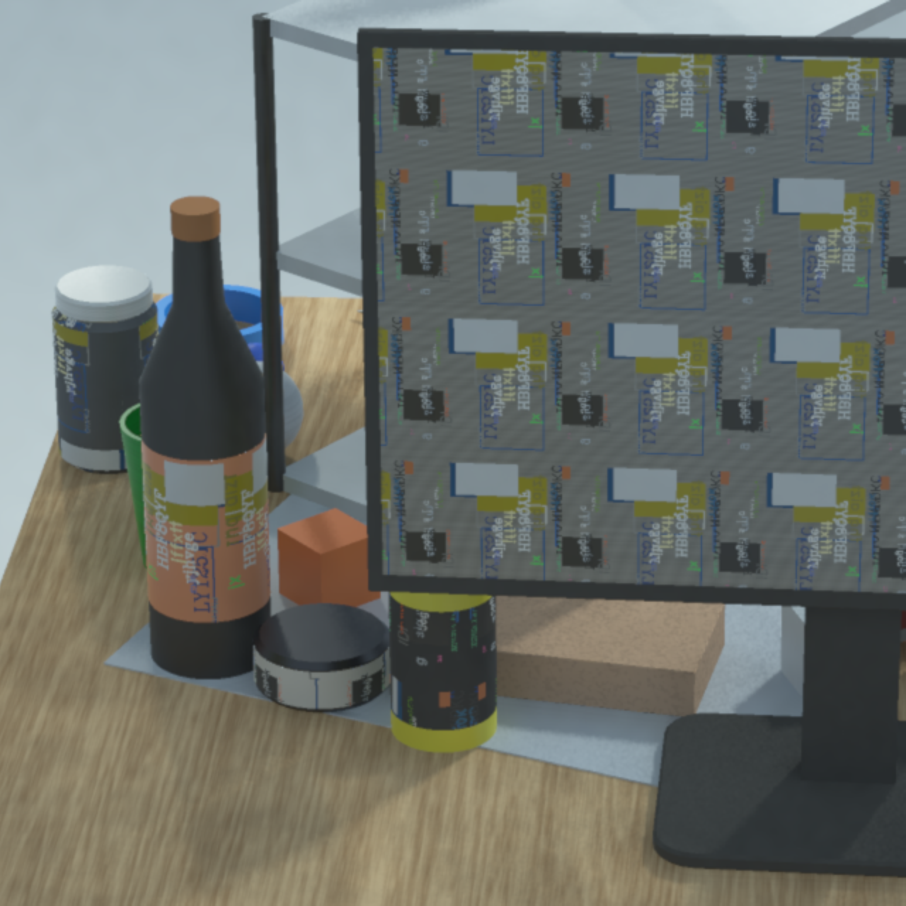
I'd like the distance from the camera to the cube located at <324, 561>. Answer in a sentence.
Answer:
Along the camera's viewing axis, the cube located at <324, 561> is 9.7 feet out.
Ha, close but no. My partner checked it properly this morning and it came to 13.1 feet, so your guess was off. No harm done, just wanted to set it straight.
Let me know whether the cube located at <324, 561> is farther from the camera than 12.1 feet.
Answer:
Yes.
